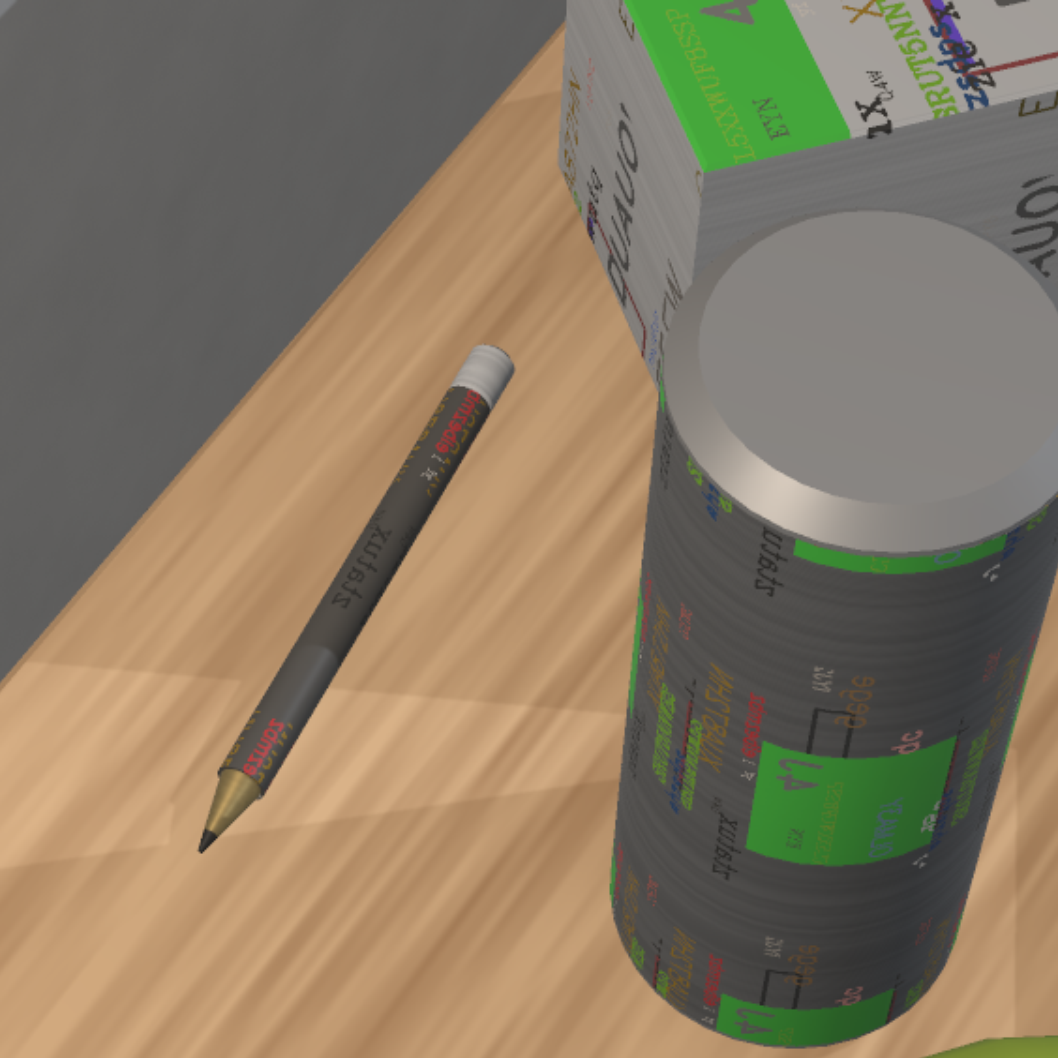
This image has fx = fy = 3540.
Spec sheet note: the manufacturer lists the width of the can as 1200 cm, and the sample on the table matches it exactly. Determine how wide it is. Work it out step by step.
1200 cm can't be right, so I'll go by the picture.
Distance ≈ 45.4 cm
Edge pixels: (640, 575), (1026, 680)
Span in the image = √((1026 - 640)² + (680 - 575)²) = 400 px
Actual span = distance × span in the image / focal length = 45.4 × 400 / 3540 = 5.1 cm
